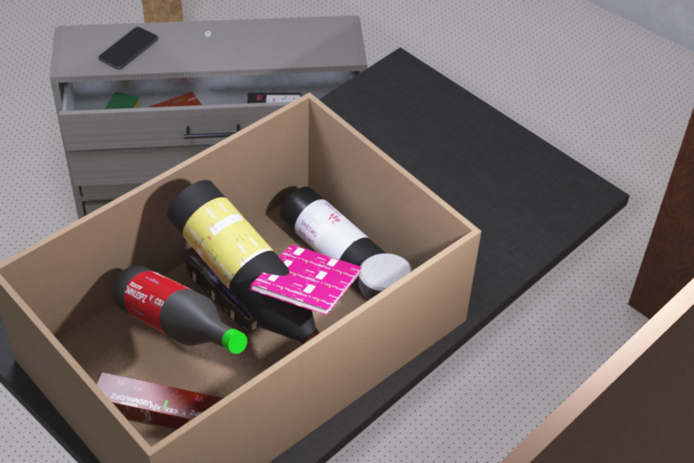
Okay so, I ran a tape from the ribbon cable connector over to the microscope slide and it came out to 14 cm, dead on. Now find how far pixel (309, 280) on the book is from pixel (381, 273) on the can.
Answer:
17 cm.
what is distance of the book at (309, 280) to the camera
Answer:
174 cm.
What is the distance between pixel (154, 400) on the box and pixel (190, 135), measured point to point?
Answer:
103 cm.
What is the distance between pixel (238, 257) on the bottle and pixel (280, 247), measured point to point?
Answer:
29 cm.
